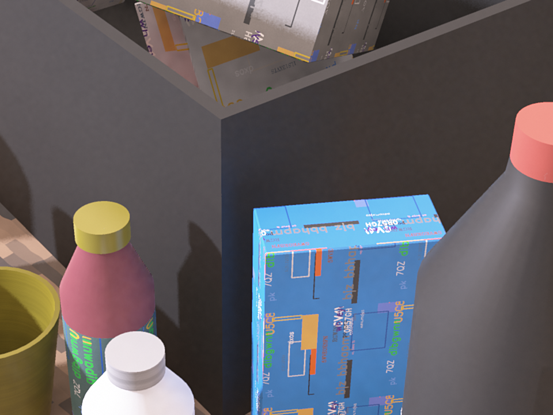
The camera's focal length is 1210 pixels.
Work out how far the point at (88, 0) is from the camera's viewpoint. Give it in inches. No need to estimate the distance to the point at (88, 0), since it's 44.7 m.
That 44.7 m doesn't fit this picture. I'd estimate 44.7 inches.
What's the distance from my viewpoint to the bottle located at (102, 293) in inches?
Looks like 25.7 inches.
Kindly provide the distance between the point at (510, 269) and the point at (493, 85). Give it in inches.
Close to 12.3 inches.
